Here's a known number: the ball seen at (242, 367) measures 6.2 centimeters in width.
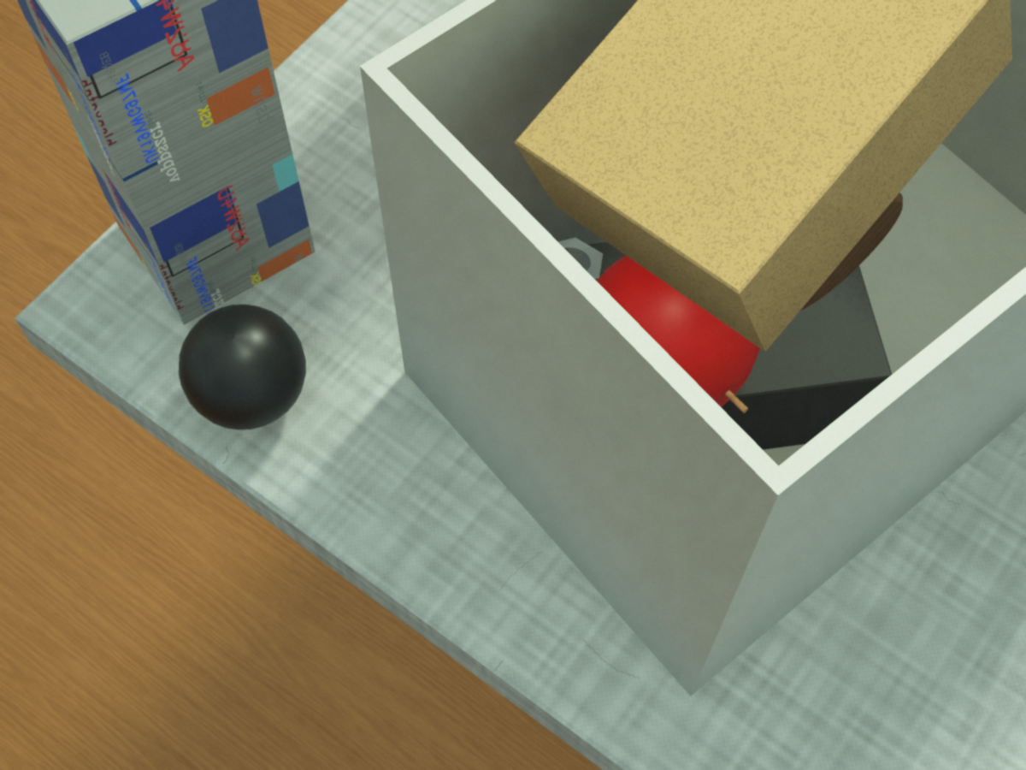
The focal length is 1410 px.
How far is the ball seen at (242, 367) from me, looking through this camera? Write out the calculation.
True span ≈ 6.2 cm (your figure)
Edge pixels: (197, 411), (286, 322)
Apparent span = √((286 - 197)² + (411 - 322)²) = 126 px
Depth = focal length · true span / apparent span = 1410 · 6.2 / 126 = 69.4 cm
